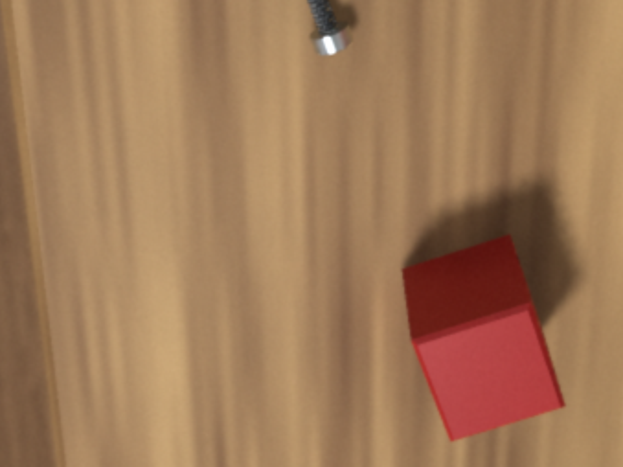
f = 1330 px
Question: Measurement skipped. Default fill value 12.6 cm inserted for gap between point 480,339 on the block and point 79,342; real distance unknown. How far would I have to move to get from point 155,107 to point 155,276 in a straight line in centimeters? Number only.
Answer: 2.7

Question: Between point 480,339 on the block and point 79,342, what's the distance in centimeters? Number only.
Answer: 6.4

